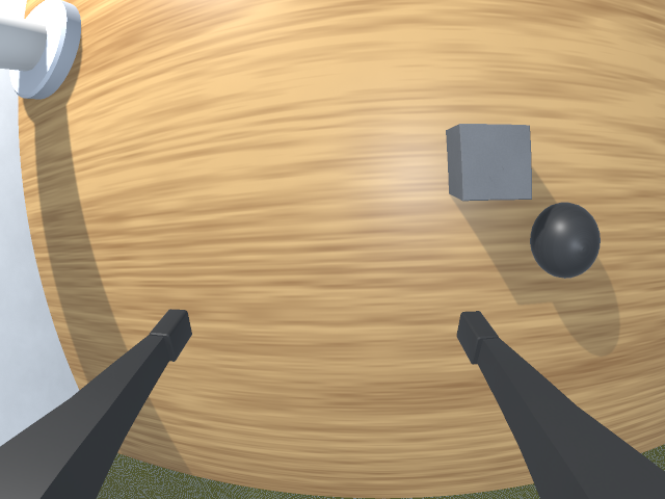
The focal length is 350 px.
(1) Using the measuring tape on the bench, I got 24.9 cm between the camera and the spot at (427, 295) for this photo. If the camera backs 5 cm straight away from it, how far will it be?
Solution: 29.9 cm
